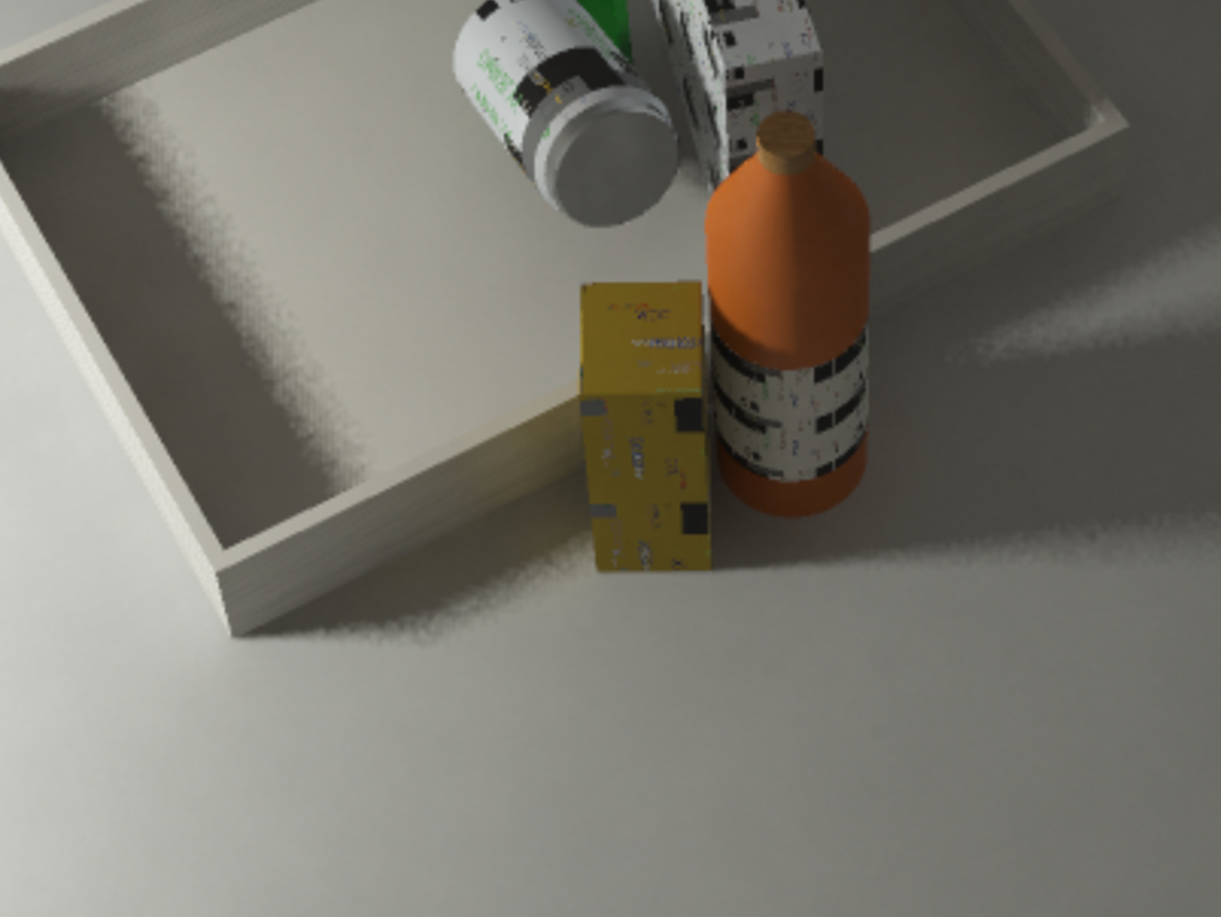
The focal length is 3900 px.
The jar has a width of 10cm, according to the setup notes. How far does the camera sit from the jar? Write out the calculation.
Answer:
Real size ~ 10.0 cm (given)
Edge pixels: (510, 153), (624, 58)
Apparent size = sqrt((624 - 510)**2 + (153 - 58)**2) = 148 px
Depth = focal length * real size / apparent size = 3900 * 10.0 / 148 = 263.5 cm
